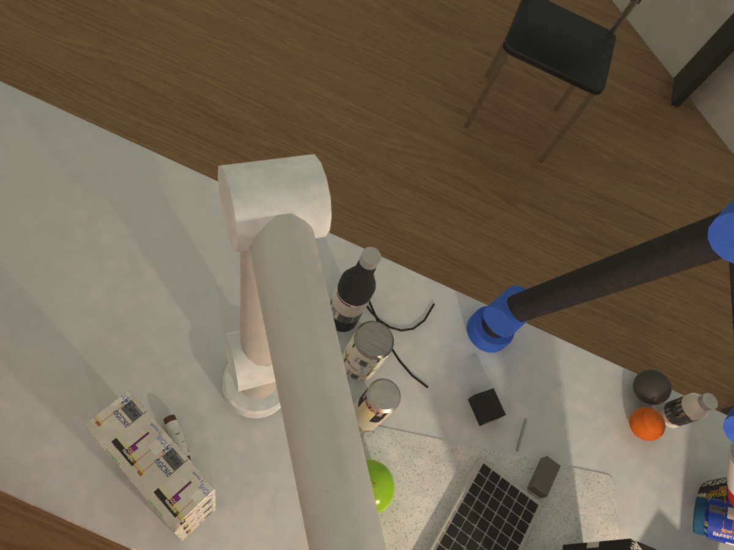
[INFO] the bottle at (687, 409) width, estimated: 50 millimeters
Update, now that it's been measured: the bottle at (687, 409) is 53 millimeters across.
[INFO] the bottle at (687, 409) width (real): 53 millimeters
